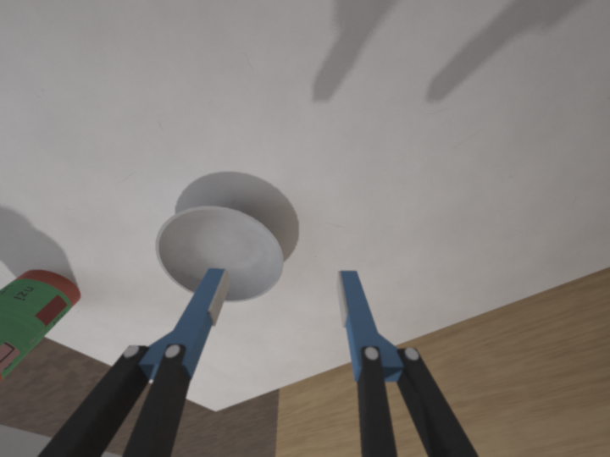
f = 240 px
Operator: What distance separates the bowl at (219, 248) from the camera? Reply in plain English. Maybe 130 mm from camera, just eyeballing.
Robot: The bowl at (219, 248) sits 253 mm from the camera.
